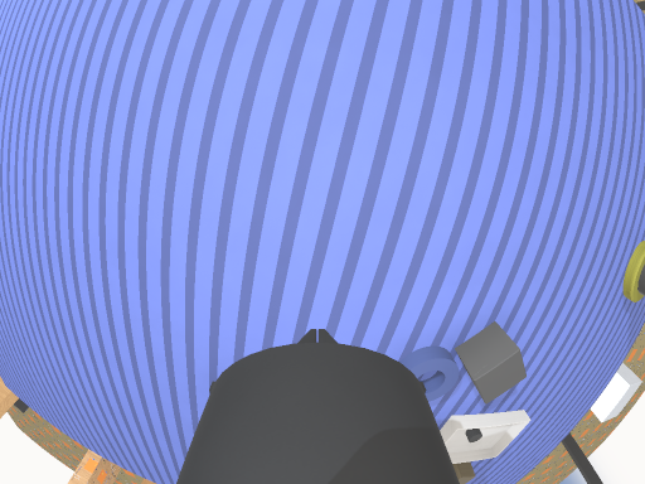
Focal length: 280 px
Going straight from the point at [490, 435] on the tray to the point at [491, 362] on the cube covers 23.2 centimetres.
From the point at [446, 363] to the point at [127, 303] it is 31.6 centimetres.
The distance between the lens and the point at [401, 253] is 21.5 centimetres.
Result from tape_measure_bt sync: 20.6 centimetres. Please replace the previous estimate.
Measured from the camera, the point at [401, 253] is 20.6 centimetres away.
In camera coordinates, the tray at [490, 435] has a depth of 28.5 centimetres.
